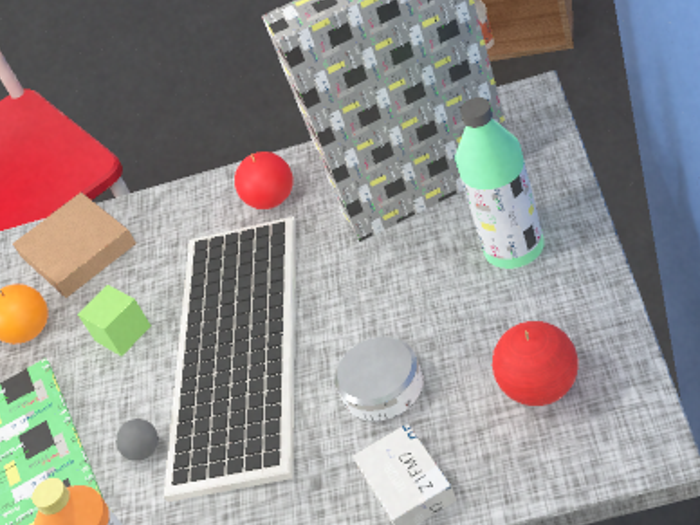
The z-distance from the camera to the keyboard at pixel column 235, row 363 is 132.8 cm.
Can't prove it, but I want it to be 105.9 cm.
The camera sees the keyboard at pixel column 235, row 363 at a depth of 132.8 cm.
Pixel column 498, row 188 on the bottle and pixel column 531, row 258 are 11.5 cm apart.
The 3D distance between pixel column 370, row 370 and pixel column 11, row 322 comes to 44.2 cm.
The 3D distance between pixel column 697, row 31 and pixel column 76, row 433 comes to 75.2 cm.
